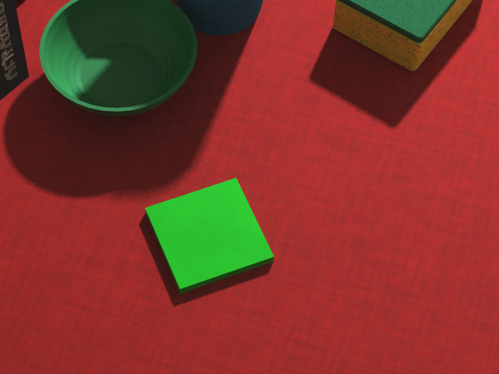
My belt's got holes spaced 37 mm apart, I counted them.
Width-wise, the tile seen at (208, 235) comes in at 67 mm.
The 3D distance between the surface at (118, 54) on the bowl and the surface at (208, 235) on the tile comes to 167 mm.
